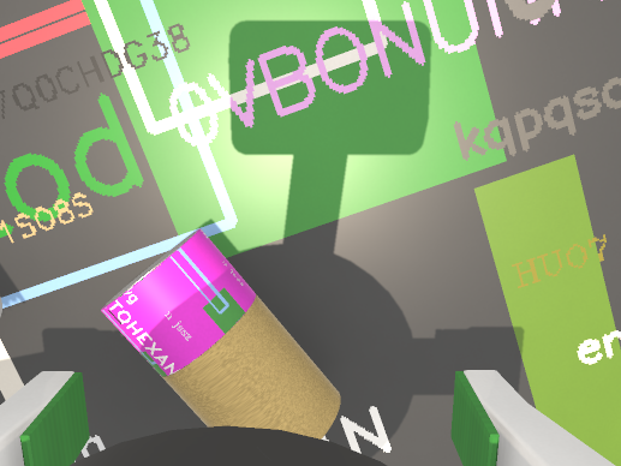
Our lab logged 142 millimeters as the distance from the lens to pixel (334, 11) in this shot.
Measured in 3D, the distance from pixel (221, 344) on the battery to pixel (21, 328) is 69 millimeters.
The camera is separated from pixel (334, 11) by 142 millimeters.
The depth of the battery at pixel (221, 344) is 128 millimeters.
